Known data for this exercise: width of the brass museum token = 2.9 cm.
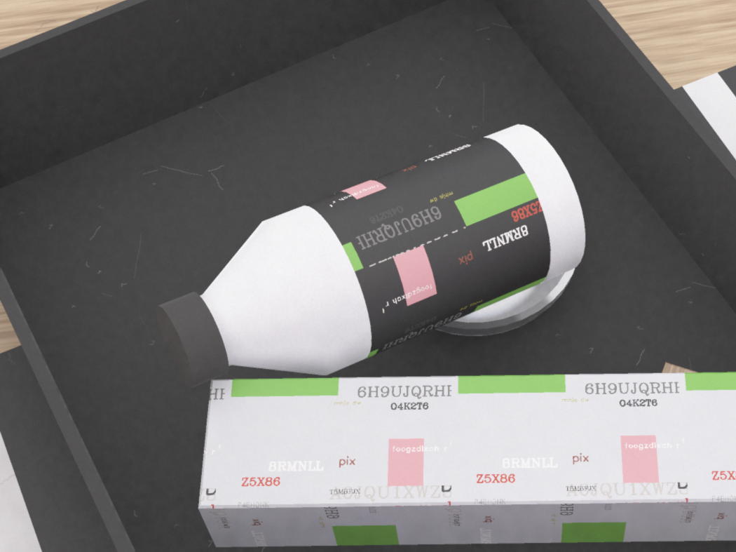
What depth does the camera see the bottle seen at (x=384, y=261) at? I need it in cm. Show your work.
True size ≈ 5.7 cm
Endpoints: (340, 191), (400, 343)
Size in the image = √((400 − 340)² + (343 − 191)²) = 163 px
Focal length ≈ 1520 px
Depth = focal length × true size ÷ size in the image = 1520 × 5.7 ÷ 163 = 53.2 cm
